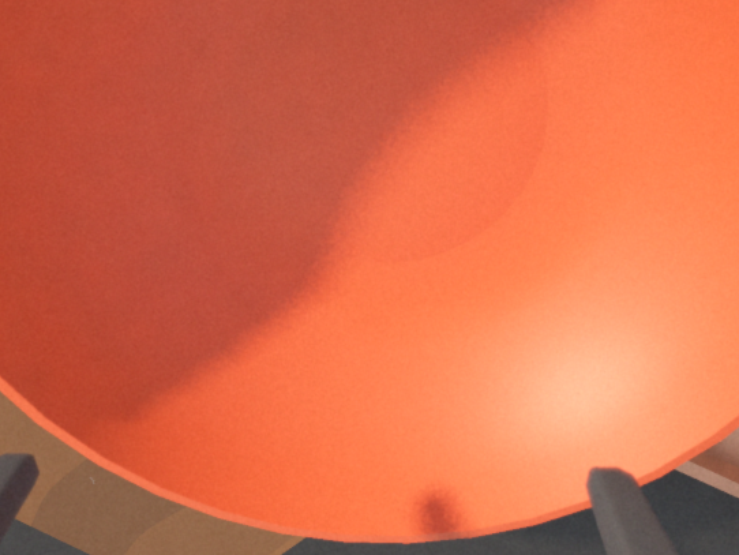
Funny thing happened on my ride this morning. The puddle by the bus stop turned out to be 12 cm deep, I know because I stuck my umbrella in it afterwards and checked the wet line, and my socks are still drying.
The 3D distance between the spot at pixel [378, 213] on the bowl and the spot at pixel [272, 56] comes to 4.9 cm.
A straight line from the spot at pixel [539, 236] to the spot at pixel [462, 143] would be 3.5 cm long.
